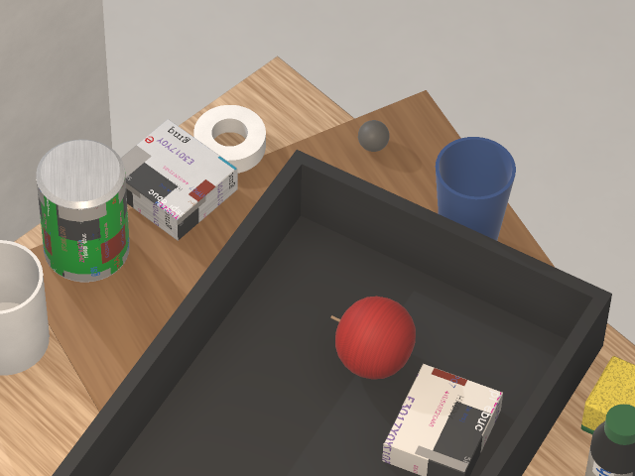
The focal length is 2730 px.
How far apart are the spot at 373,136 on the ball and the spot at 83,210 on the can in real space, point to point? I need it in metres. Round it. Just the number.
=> 0.3
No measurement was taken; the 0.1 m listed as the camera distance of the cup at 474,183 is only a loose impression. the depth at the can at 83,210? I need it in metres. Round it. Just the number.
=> 2.3
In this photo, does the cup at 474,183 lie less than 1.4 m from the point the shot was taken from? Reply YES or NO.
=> NO
